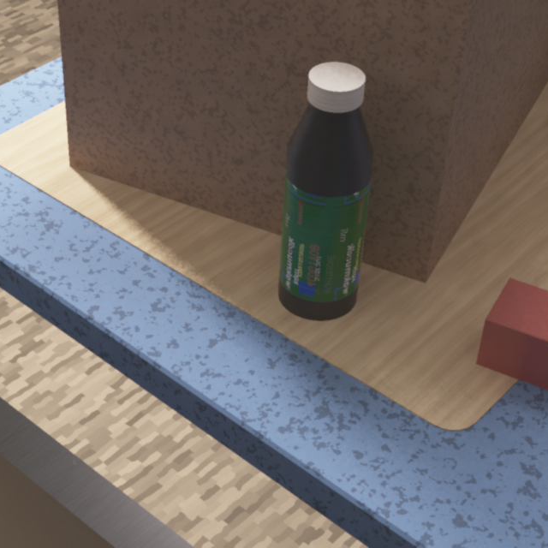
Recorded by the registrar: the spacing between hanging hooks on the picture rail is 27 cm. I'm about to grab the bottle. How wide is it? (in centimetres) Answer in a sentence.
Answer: The true width of the bottle is 4.7 cm.
